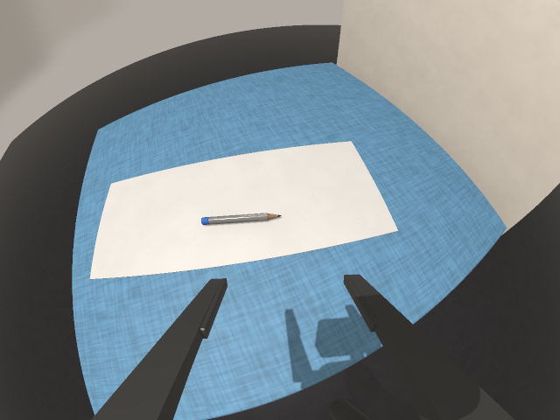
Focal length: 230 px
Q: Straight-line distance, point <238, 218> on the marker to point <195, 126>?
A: 0.281 metres
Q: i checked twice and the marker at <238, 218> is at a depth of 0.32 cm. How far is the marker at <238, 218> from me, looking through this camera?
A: Roughly 0.318 metres. The 0.32 cm figure must have the wrong number or unit.
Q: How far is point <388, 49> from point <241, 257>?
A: 0.636 metres
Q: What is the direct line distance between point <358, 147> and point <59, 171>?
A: 2.507 metres
